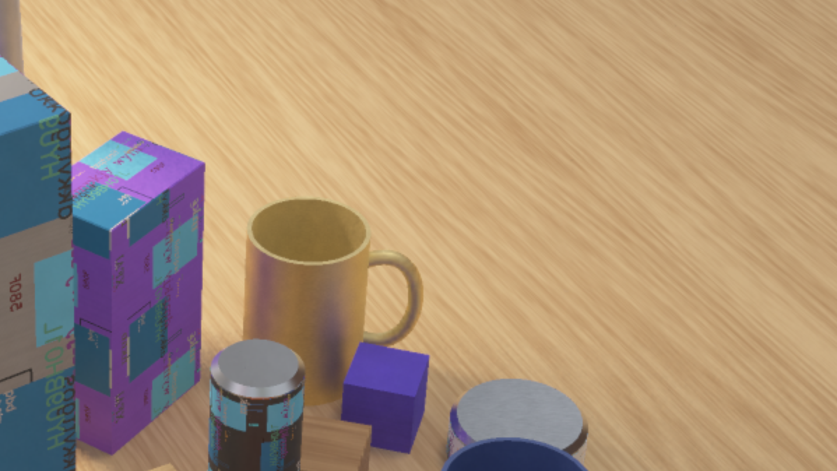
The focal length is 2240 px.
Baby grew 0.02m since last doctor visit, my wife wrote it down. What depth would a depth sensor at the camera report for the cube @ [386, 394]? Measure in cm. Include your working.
True span ≈ 5.1 cm
Endpoints: (342, 390), (423, 405)
Span in the image = √((423 - 342)² + (405 - 390)²) = 82 px
Distance from the camera = focal length × true span / span in the image = 2240 × 5.1 / 82 = 139.3 cm
